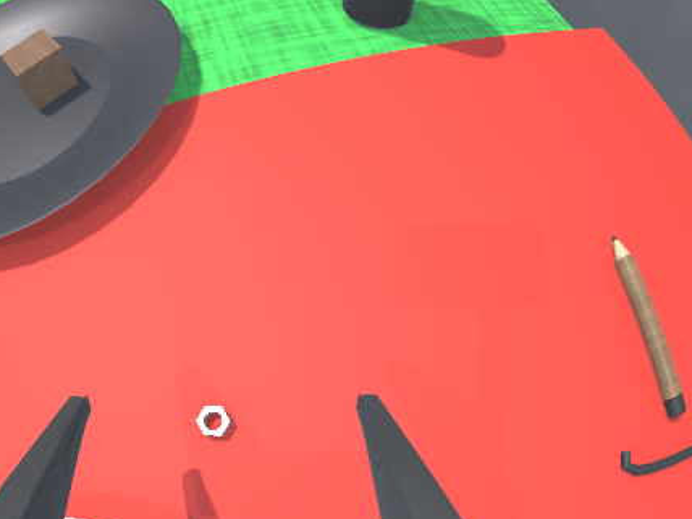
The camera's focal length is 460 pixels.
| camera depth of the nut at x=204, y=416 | 18.5 cm |
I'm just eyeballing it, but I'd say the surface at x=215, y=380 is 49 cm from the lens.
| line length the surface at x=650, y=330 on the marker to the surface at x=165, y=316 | 26.6 cm |
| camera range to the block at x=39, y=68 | 22.2 cm |
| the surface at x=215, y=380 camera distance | 19.9 cm |
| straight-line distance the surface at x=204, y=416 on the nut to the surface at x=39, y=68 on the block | 22.9 cm |
